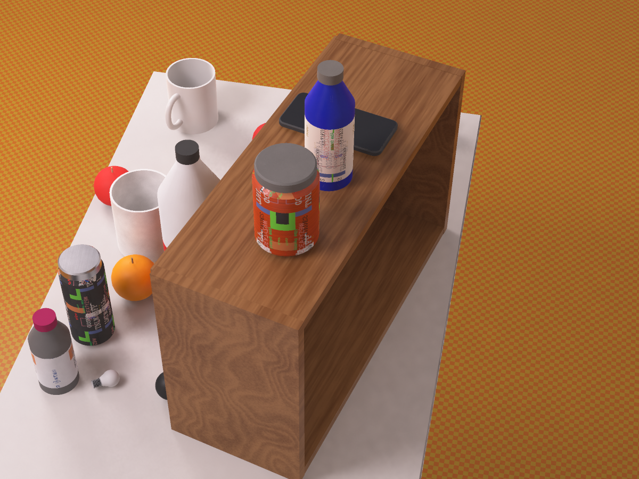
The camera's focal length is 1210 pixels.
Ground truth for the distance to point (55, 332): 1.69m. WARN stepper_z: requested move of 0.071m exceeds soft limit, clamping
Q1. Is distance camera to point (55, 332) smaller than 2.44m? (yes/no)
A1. yes

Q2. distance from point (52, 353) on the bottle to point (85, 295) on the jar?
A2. 0.1m

